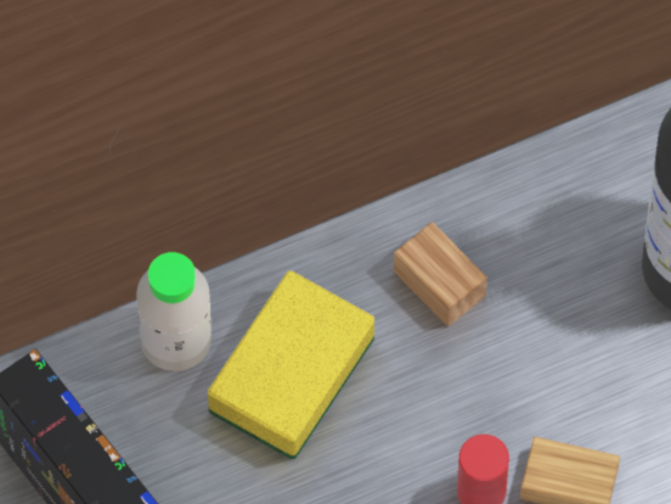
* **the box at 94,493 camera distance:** 3.41 m
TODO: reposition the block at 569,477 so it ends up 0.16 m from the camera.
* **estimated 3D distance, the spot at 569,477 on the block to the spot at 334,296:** 0.19 m
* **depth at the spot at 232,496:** 3.52 m
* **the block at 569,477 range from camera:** 3.5 m
